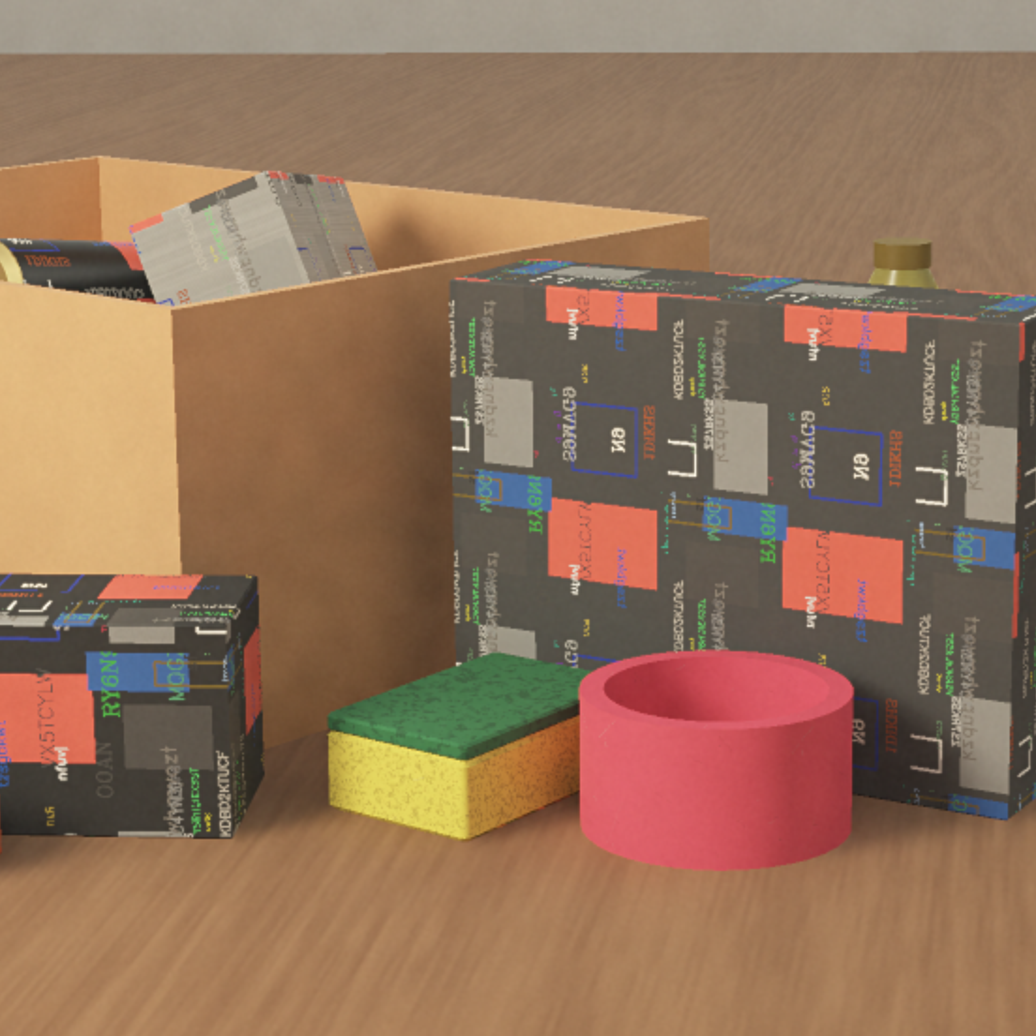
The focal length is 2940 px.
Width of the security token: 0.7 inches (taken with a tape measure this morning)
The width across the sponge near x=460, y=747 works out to 3.6 inches.
